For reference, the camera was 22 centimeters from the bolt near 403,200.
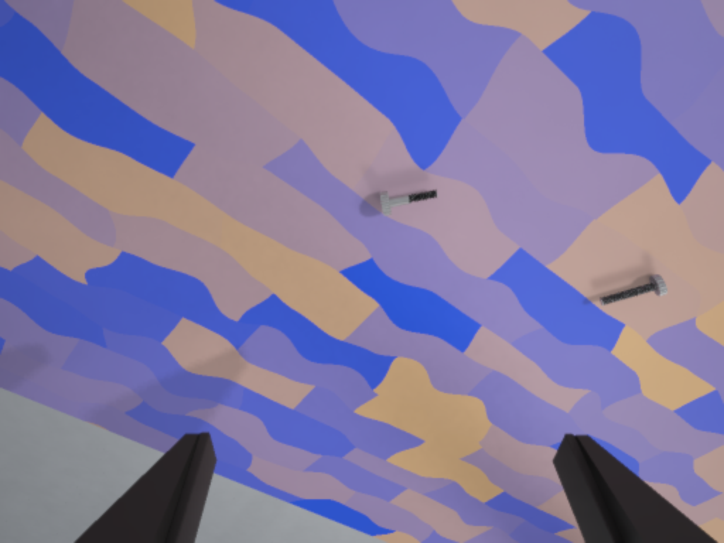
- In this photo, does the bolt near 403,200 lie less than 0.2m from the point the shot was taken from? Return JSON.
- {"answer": false}
